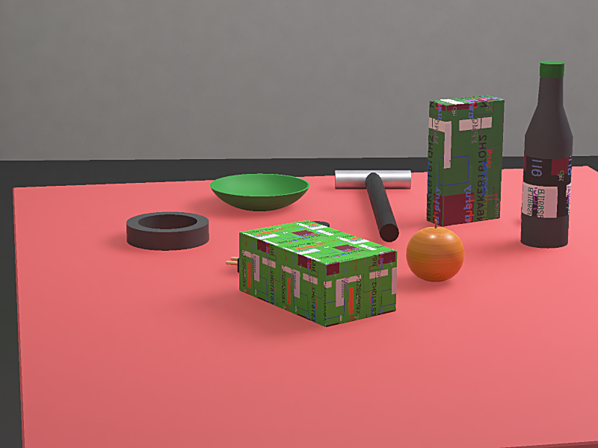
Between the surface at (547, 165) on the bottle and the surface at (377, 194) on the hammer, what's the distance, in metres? 0.29
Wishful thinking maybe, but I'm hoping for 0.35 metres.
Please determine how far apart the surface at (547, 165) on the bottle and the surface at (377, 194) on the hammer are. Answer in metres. 0.29
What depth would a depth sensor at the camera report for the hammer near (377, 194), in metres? 2.11
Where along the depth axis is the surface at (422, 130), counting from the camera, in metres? 5.44
